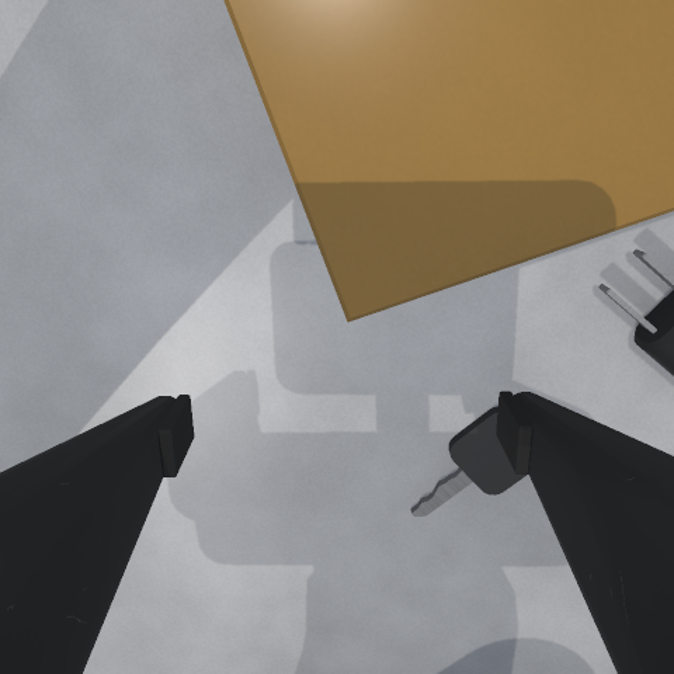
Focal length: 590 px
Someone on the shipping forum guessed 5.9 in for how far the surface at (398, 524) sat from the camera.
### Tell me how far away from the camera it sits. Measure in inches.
7.9 in

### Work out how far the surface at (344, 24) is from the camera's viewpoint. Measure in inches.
3.3 in

